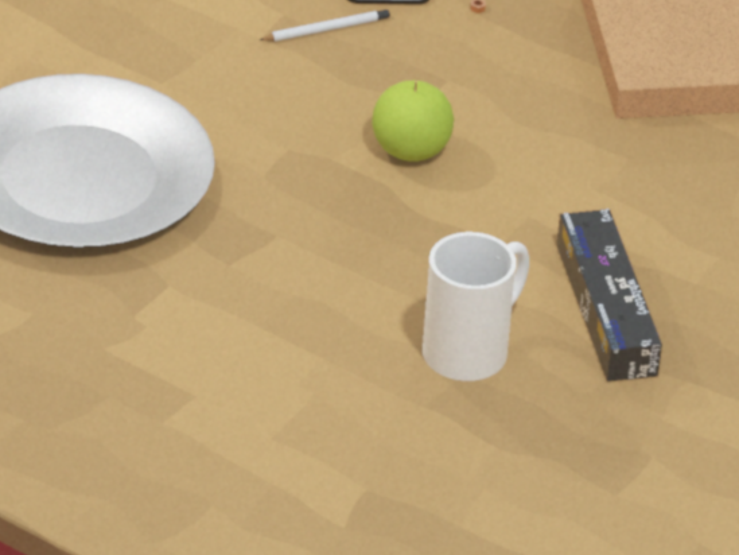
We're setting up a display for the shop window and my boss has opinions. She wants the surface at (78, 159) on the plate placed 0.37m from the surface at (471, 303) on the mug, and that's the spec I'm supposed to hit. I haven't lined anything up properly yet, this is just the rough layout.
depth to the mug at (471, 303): 3.98m
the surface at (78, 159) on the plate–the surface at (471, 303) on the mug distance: 0.42m
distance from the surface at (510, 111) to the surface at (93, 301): 0.45m
